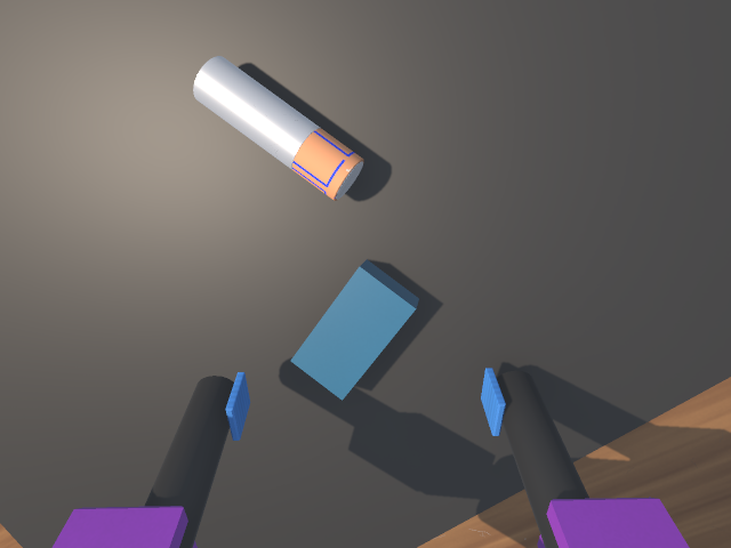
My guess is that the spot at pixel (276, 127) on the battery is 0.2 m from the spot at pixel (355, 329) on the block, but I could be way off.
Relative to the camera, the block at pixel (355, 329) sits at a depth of 0.14 m.
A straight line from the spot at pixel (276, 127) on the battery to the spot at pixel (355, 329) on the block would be 0.06 m long.
